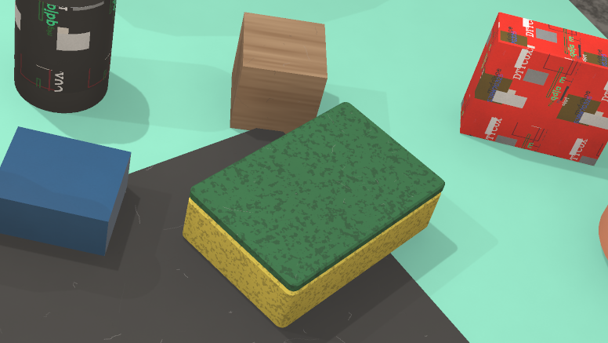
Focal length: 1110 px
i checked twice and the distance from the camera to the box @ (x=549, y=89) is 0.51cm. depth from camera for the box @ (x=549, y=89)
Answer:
About 62.5cm, going by the photo. Is 0.51cm a typo?
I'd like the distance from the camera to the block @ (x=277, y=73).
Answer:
Approximately 59.3cm
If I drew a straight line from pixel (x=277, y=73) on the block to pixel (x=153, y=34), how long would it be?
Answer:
Approximately 10.7cm
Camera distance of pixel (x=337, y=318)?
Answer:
Approximately 54.1cm
